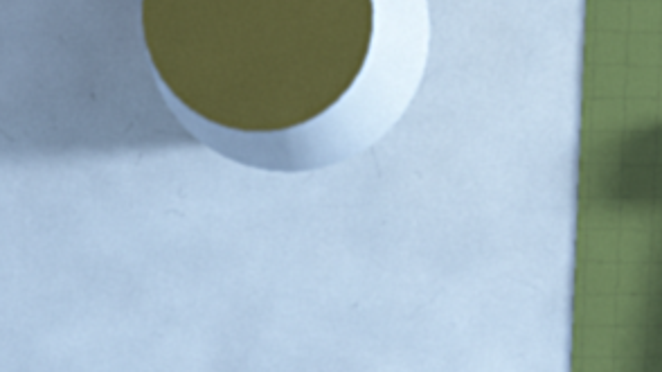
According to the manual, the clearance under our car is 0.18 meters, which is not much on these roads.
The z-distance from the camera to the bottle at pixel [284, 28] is 0.12 meters.
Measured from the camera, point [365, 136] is 0.16 meters away.
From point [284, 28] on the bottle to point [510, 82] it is 0.16 meters.
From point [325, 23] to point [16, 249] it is 0.18 meters.
